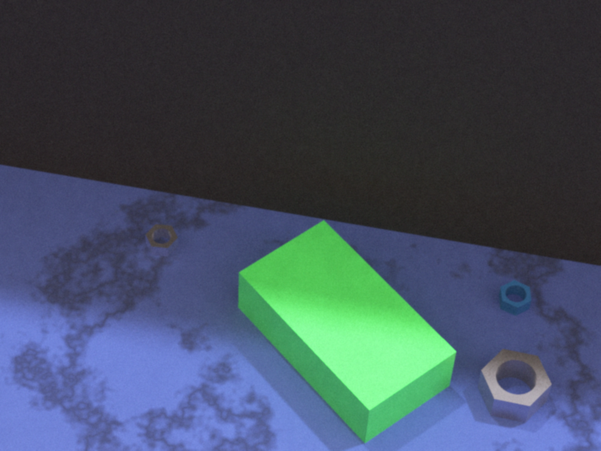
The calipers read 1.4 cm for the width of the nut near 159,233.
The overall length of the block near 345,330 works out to 9 cm.
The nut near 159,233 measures 1.4 cm across.
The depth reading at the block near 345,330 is 72.9 cm.
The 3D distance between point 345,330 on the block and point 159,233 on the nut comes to 10.7 cm.
